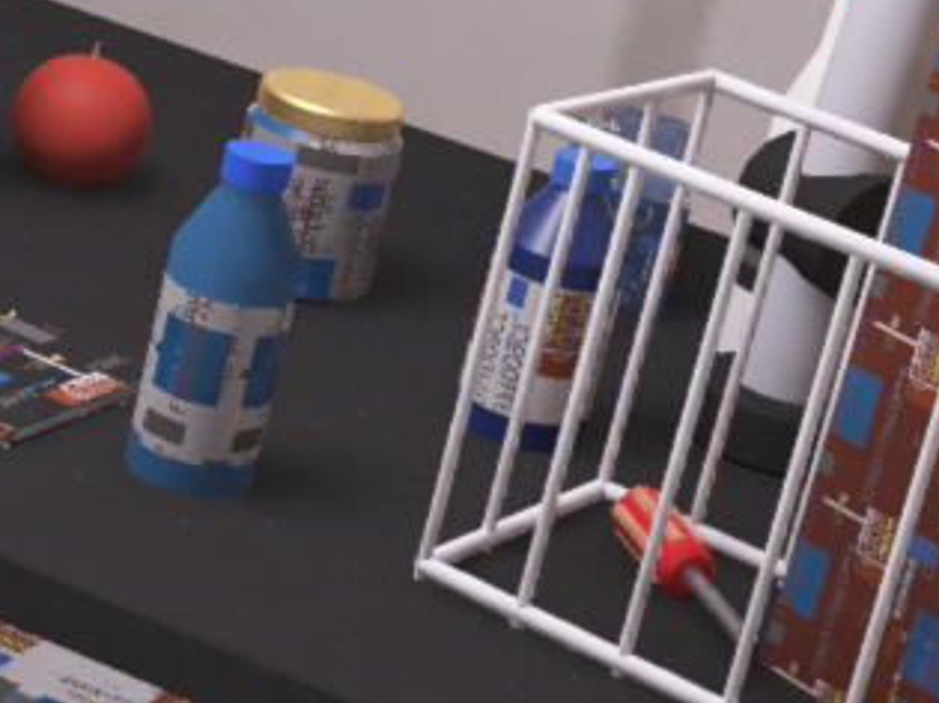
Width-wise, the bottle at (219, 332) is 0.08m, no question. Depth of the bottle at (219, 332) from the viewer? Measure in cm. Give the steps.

True size ≈ 8.0 cm (from the question)
Edges: (158, 303), (283, 332)
Size in pixels = √((283 - 158)² + (332 - 303)²) = 128 px
Focal length ≈ 3140 px
Distance from the camera = focal length · true size / size in pixels = 3140 · 8.0 / 128 = 196.2 cm
